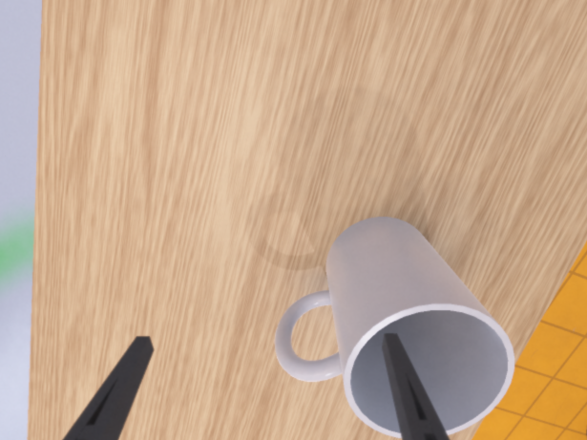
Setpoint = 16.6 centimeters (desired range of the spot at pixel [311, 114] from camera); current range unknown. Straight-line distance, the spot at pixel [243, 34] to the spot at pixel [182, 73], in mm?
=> 44 mm
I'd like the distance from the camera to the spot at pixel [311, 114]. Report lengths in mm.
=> 217 mm
